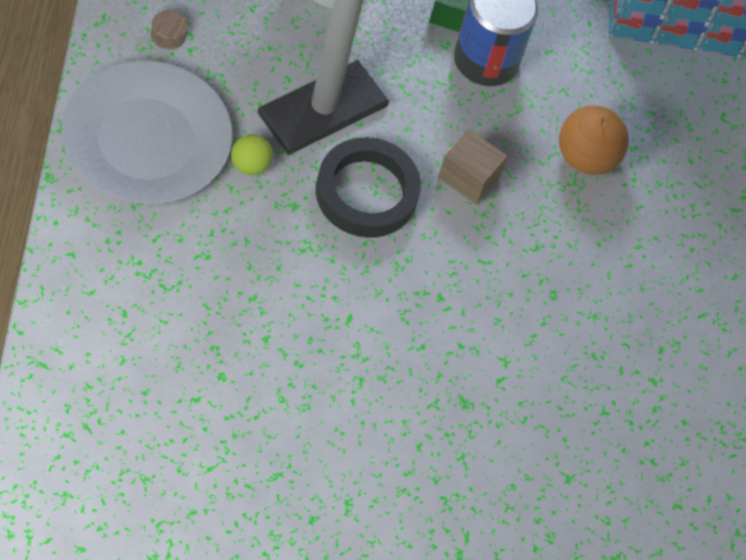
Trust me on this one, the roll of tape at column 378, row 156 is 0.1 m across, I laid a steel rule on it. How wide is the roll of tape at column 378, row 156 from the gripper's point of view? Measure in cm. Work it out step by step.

Physical span = 10.0 cm (your figure)
Answer: 10.0 cm
